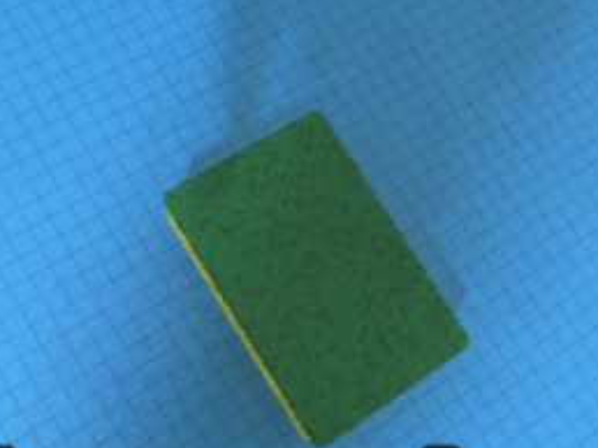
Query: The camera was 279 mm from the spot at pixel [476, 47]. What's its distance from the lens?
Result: 279 mm
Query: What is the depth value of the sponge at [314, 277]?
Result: 215 mm
